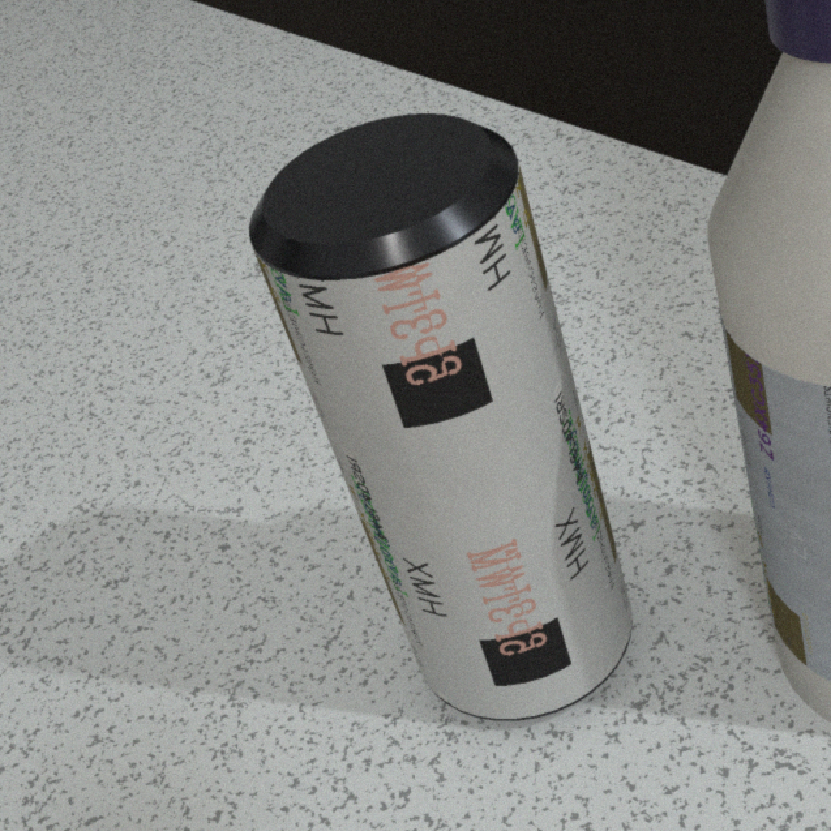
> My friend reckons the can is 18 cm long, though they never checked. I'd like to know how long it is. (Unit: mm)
approx. 138 millimeters
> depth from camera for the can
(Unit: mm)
approx. 270 millimeters
